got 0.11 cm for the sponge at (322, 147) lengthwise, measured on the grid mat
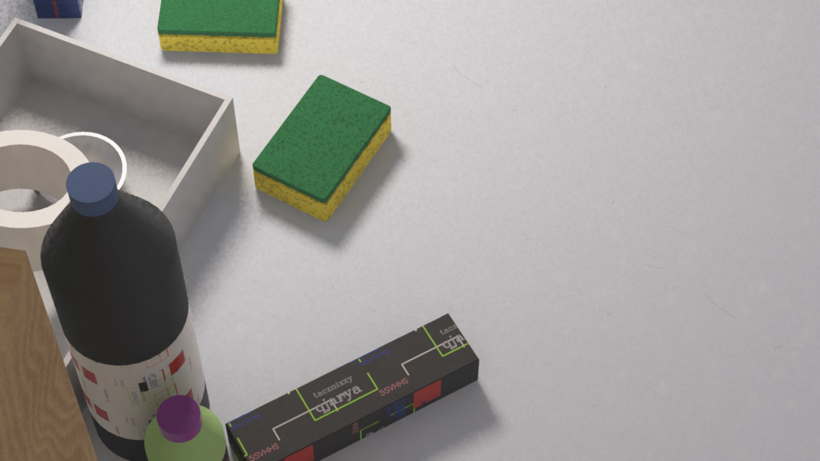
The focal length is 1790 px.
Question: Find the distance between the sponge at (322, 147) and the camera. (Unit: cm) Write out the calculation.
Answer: 0.11 cm can't be right, so I'll go by the picture.
Physical span ≈ 11.2 cm
Edge pixels: (283, 201), (360, 92)
Apparent span = √((360 − 283)² + (201 − 92)²) = 133 px
Depth = focal length × physical span ÷ apparent span = 1790 × 11.2 ÷ 133 = 150.7 cm
